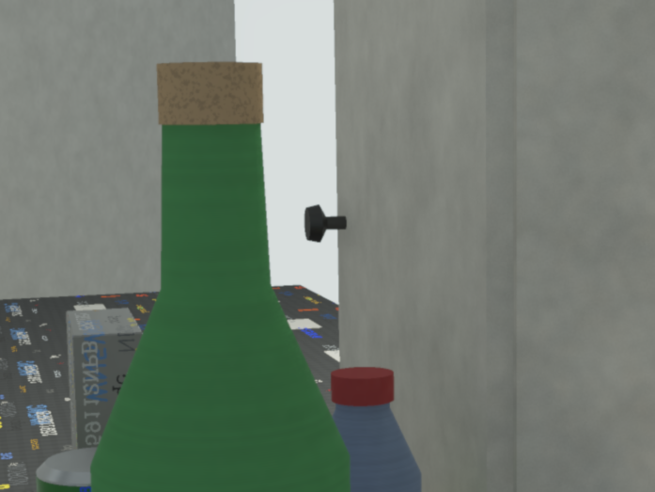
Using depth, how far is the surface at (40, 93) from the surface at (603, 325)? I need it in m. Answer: 3.899 m
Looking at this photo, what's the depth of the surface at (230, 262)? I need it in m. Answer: 0.391 m
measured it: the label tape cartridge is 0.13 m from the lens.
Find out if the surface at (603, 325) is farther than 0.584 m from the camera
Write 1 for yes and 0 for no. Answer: 1
